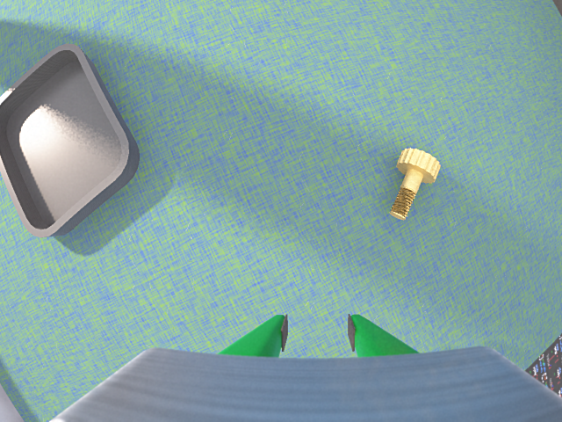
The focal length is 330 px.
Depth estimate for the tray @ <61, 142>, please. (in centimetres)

25.6 centimeters

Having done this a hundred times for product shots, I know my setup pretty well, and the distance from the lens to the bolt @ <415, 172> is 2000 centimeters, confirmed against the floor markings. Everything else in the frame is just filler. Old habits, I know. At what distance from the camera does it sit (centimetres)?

Roughly 26.7 centimeters. The 2000 centimeters figure must have the wrong number or unit.

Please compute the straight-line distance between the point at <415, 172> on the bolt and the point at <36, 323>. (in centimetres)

39.1 centimeters

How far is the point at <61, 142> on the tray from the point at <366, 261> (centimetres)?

30.6 centimeters

